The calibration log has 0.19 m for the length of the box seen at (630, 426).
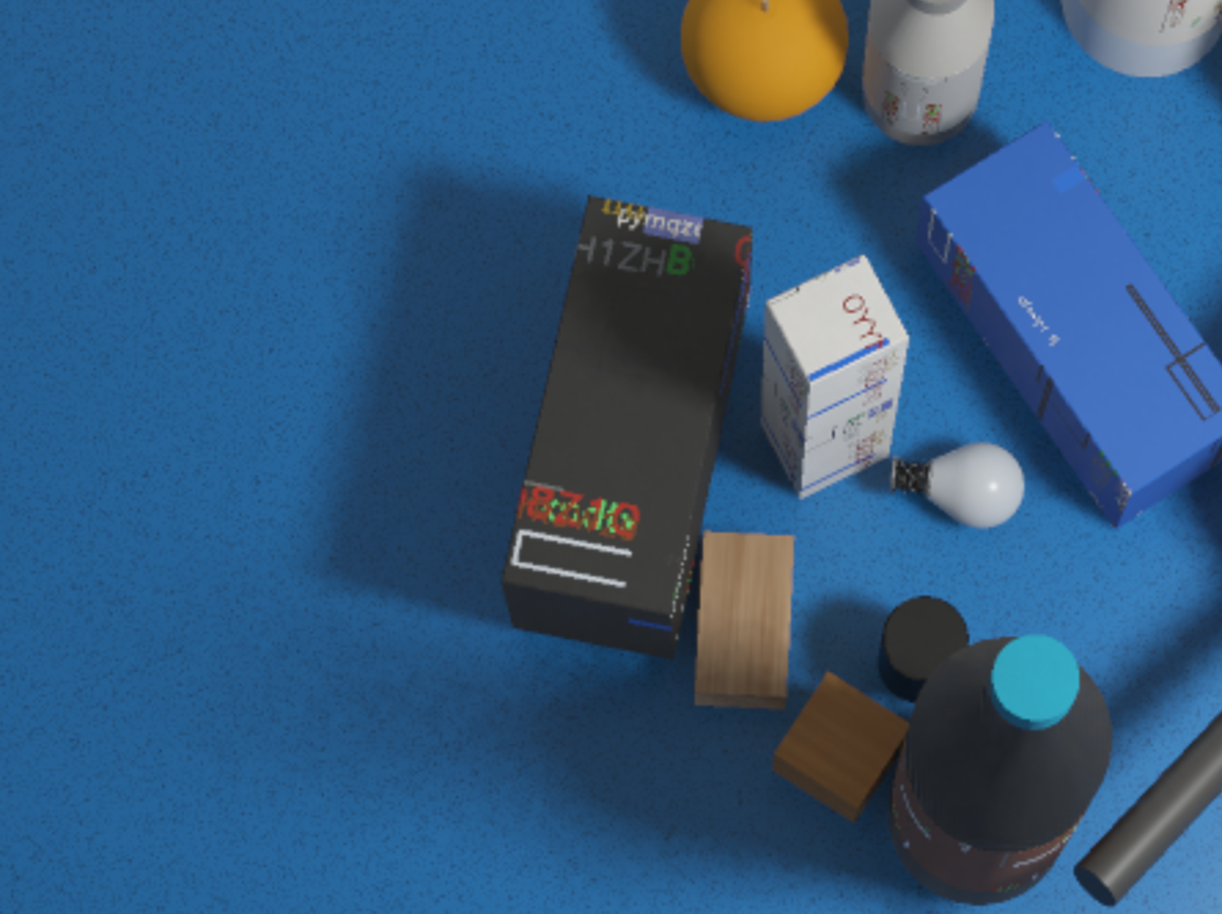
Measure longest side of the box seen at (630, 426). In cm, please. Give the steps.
Actual span = 19.0 cm, as given
So the length is 19.0 cm.
